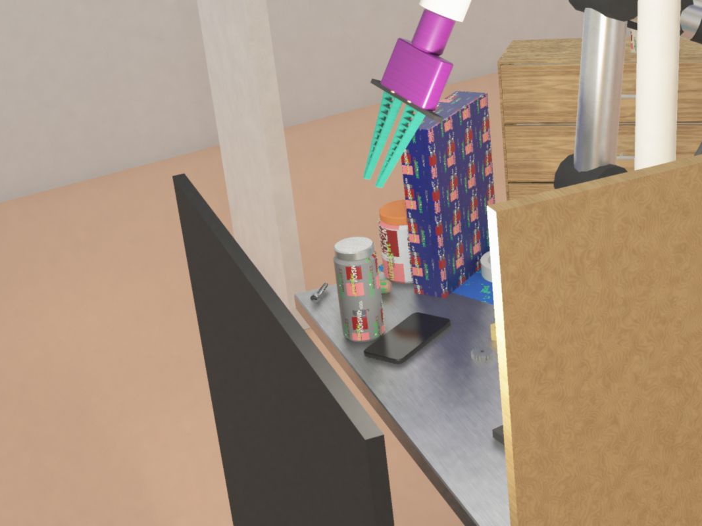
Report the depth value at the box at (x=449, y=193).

About 2.12 meters

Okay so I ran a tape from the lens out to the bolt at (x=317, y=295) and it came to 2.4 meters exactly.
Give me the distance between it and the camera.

2.4 meters

